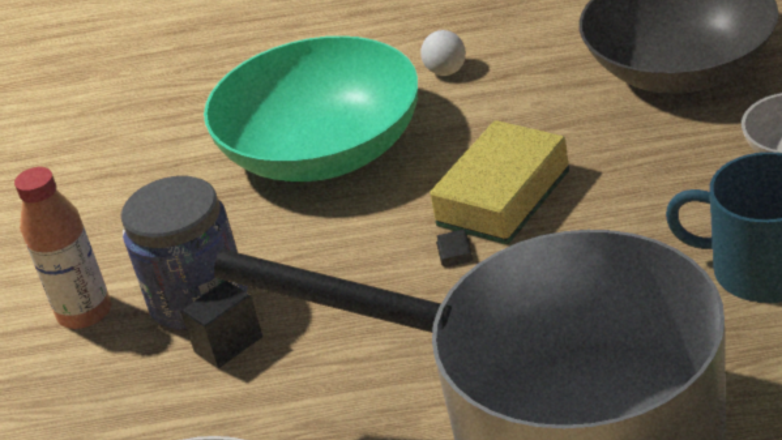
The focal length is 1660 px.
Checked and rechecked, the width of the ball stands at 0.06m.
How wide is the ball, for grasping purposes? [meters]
0.06m
